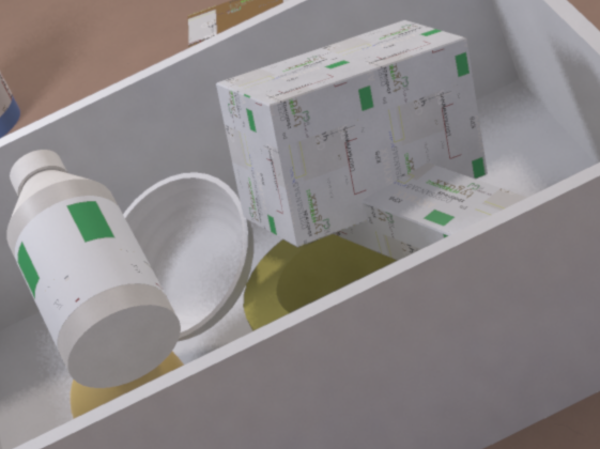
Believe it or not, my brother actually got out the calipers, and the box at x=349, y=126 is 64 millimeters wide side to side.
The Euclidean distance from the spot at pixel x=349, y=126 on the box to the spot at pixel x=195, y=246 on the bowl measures 111 millimeters.
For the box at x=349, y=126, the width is 64 millimeters.
